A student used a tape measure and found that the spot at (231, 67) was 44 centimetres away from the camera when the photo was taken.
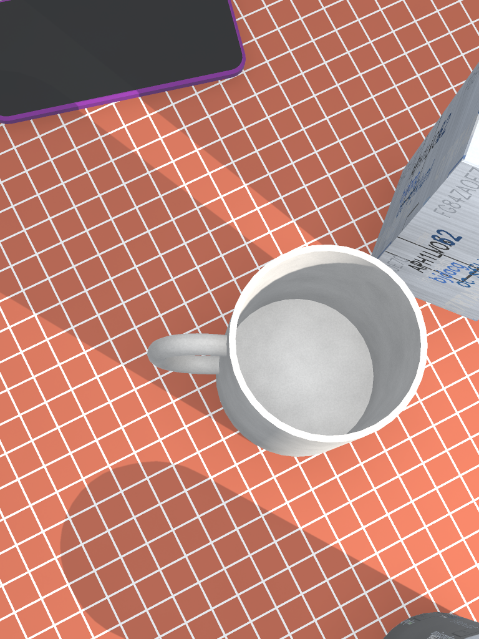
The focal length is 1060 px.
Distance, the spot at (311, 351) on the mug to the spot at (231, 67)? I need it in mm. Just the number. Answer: 123
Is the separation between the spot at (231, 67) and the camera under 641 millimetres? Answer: Yes.
